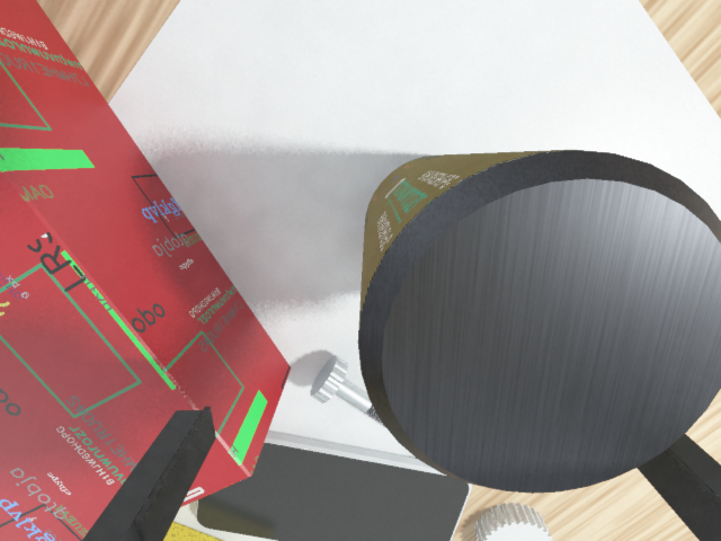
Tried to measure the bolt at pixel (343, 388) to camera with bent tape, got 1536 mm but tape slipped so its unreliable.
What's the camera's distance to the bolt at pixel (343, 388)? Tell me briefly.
Along the camera's viewing axis, the bolt at pixel (343, 388) is 186 mm out.

